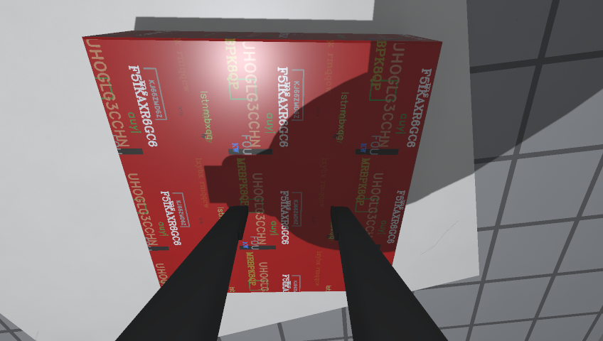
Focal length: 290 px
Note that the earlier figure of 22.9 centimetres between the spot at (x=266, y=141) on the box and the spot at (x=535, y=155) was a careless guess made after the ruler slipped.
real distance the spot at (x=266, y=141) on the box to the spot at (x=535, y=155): 17.1 centimetres
